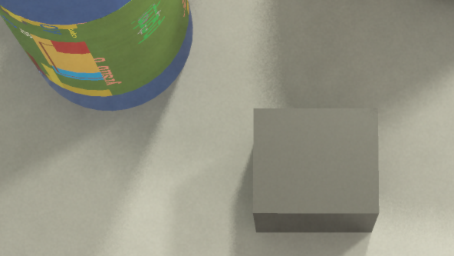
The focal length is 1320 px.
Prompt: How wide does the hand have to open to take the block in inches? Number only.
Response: 1.2

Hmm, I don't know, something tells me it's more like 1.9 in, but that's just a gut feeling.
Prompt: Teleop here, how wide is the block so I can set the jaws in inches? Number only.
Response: 1.2

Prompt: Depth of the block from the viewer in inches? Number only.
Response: 12.2

